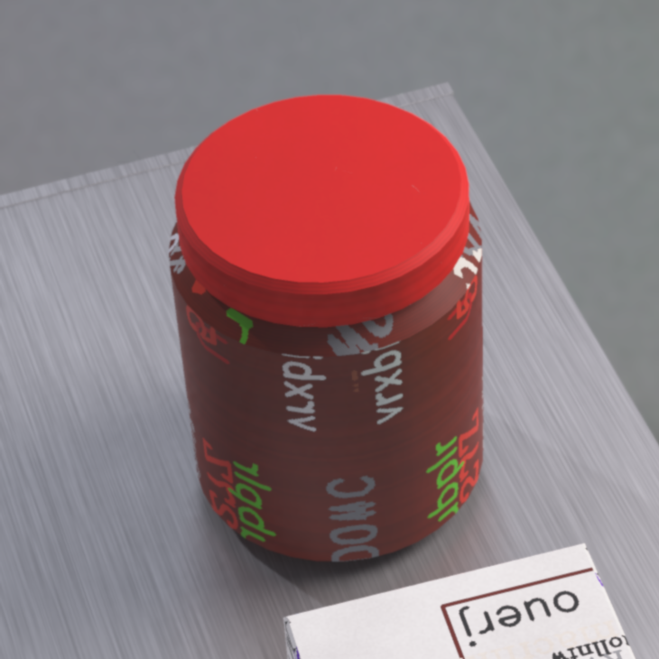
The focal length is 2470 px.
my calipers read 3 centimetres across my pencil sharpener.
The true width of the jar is 8 centimetres.
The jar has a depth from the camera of 59 centimetres.
